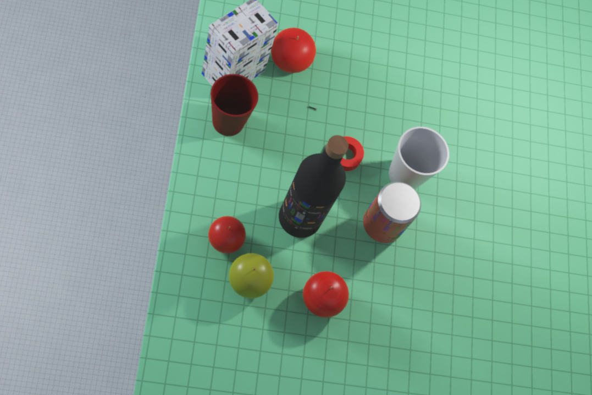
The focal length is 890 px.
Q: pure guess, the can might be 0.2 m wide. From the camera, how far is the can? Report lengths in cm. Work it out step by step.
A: True size ≈ 7.1 cm
Edge pixels: (374, 199), (409, 225)
Size in the image = sqrt((409 - 374)^2 + (225 - 199)^2) = 44 px
Distance from the camera = focal length * true size / size in the image = 890 * 7.1 / 44 = 143.6 cm
